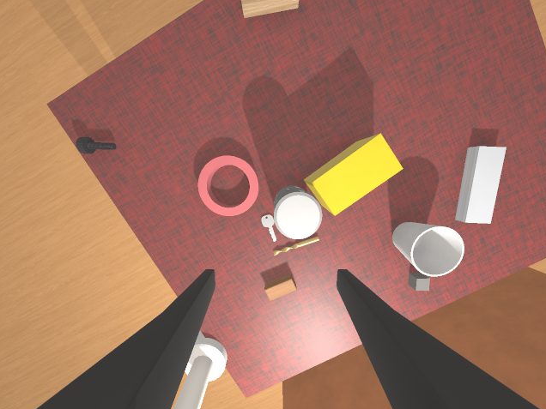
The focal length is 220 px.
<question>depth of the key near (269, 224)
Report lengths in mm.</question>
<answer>about 419mm</answer>
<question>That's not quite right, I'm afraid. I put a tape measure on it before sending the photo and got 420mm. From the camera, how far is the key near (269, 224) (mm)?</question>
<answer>420mm</answer>
